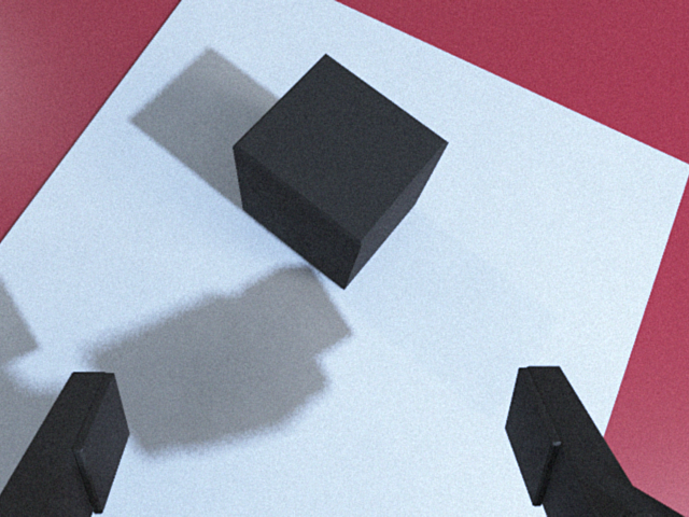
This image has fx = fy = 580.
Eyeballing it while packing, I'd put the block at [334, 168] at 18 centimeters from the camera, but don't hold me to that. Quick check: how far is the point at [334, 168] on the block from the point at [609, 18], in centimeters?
About 17.2 centimeters.

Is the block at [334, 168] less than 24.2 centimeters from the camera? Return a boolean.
True

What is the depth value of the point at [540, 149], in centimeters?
Somewhere near 23.6 centimeters.

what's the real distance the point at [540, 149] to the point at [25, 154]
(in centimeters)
~20 centimeters

